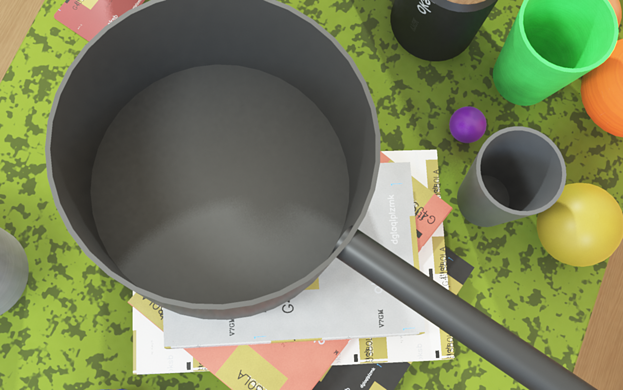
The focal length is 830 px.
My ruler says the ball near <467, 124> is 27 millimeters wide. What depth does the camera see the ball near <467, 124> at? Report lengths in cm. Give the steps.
Physical size = 2.7 cm (your figure)
Edges: (453, 113), (482, 135)
Size in pixels = sqrt((482 - 453)^2 + (135 - 113)^2) = 36 px
Depth = focal length * physical size / size in pixels = 830 * 2.7 / 36 = 62.2 cm
